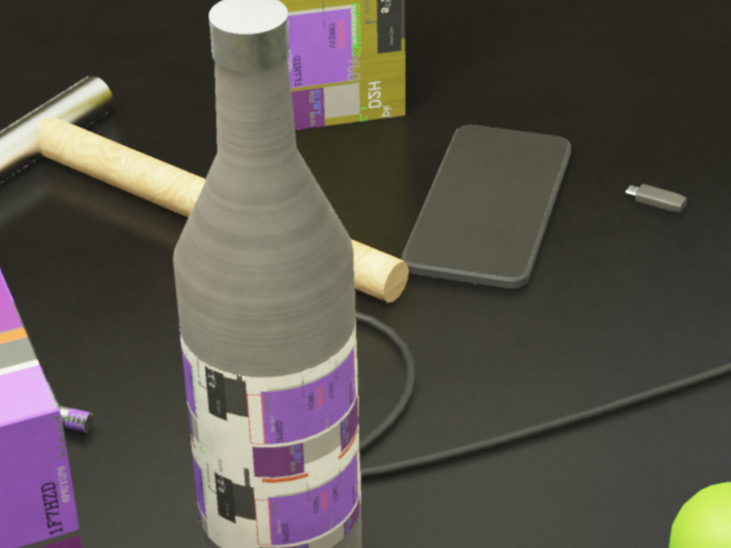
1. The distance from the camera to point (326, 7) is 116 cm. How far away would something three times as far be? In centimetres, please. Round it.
348
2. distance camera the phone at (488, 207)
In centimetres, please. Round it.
112
